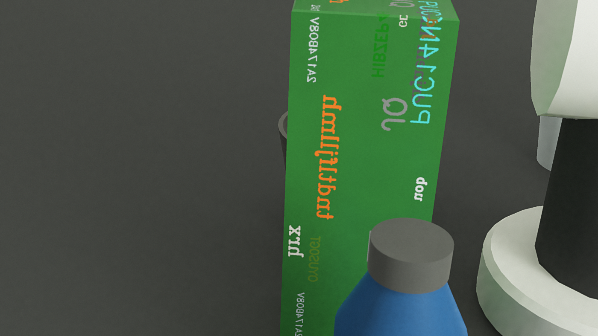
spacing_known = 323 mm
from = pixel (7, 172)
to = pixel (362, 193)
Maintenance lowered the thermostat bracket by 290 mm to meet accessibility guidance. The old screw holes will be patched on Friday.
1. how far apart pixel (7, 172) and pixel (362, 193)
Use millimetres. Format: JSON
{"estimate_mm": 323}
